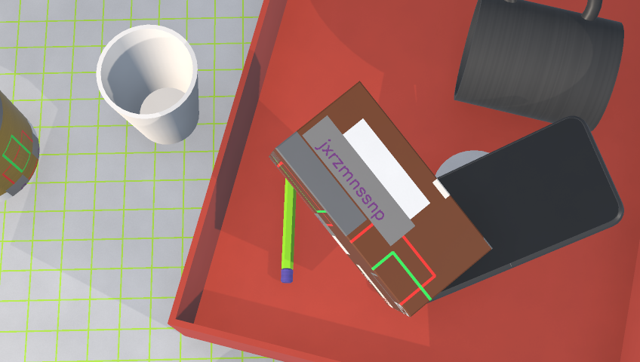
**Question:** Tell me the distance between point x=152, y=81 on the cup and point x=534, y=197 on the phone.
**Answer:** Roughly 285mm in a straight line.

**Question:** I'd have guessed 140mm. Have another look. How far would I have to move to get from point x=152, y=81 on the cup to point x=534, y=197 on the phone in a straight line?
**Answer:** Roughly 285mm.

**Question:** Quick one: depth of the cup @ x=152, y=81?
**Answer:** Looks like 659mm.

